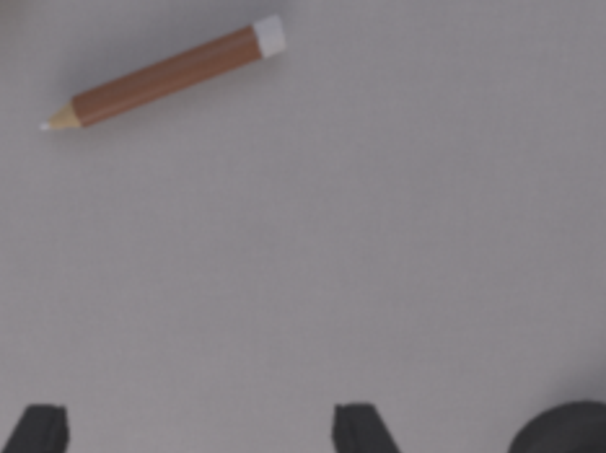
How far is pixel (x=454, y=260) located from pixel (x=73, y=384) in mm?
About 261 mm
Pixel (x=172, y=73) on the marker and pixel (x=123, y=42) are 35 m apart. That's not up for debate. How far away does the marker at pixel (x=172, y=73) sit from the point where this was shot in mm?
About 300 mm
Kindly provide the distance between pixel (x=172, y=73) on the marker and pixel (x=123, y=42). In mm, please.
It looks closer to 35 mm, so I'd double-check that 35 m.
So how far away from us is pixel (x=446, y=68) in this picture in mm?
About 339 mm
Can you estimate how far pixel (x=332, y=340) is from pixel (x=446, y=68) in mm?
About 174 mm
